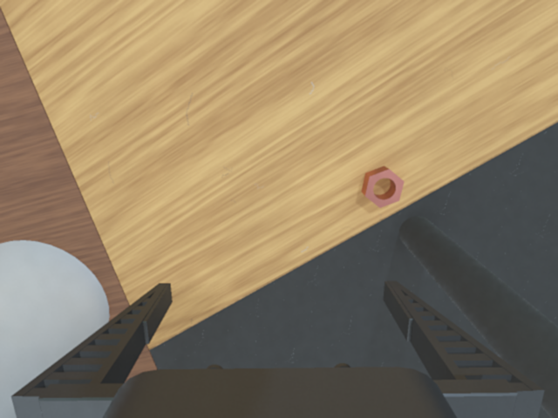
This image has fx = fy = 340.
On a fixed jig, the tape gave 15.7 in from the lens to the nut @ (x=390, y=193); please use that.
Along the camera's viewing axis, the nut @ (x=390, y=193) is 15.7 in out.
